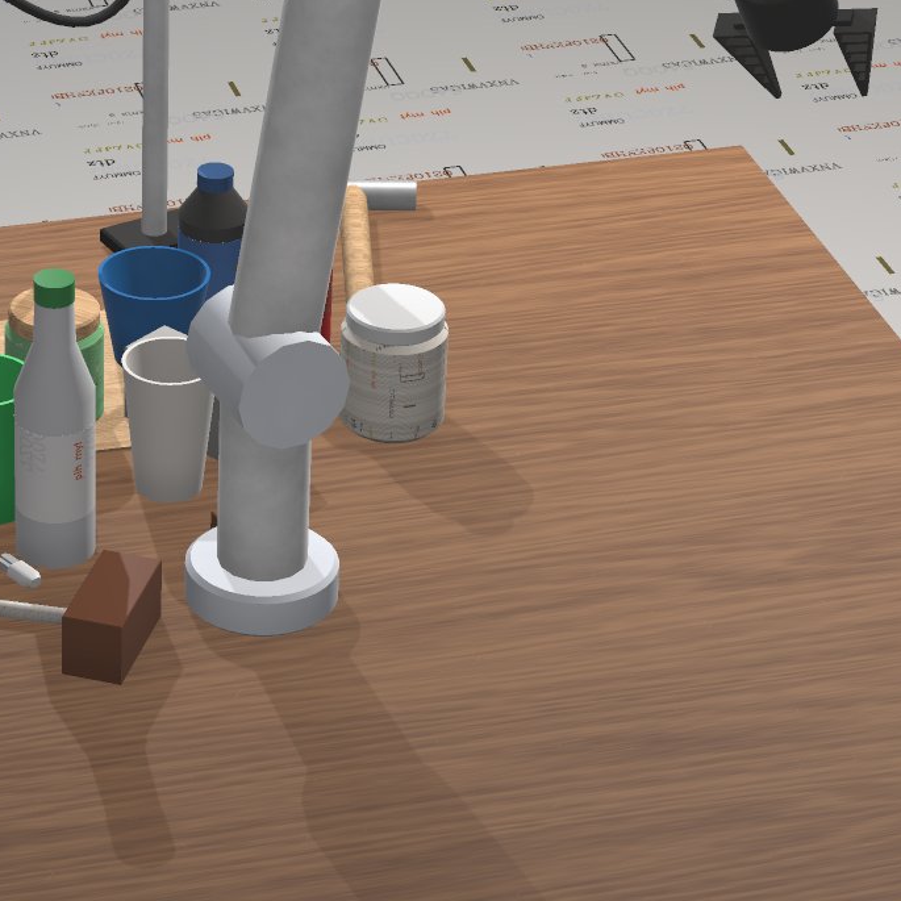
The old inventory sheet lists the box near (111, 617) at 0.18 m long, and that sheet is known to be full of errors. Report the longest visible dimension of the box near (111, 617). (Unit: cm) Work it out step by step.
Depth ≈ 293.1 cm
Edges: (76, 676), (145, 558)
Span in pixels = √((145 - 76)² + (676 - 558)²) = 137 px
Focal length ≈ 4070 px
Actual span = depth × span in pixels / focal length = 293.1 × 137 / 4070 = 9.9 cm
